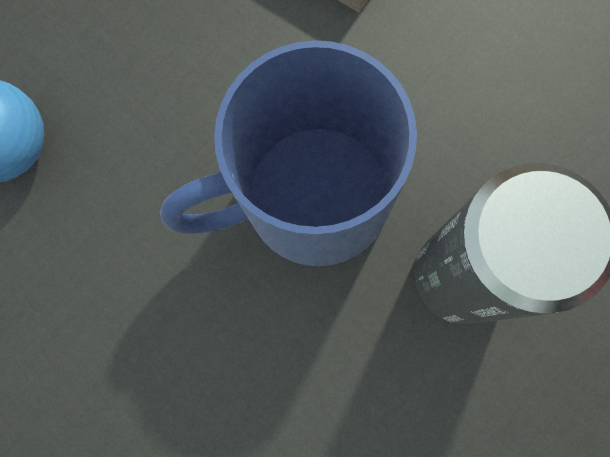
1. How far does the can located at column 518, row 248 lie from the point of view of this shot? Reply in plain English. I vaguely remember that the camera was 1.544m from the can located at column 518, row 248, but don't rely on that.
0.211m, roughly.
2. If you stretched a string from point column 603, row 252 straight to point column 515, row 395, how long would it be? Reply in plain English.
My estimate is 0.146m.
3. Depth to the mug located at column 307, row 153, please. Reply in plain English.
Looks like 0.355m.
